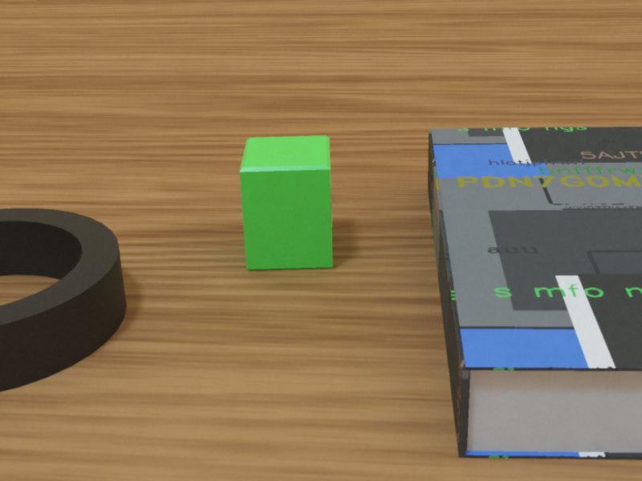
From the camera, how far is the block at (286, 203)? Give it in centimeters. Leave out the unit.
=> 36.9
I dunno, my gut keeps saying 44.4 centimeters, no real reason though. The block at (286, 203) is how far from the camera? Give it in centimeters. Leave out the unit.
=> 36.9
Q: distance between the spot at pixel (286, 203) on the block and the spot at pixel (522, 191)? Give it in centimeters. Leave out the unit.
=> 9.2
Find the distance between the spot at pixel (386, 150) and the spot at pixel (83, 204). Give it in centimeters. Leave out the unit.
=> 16.2
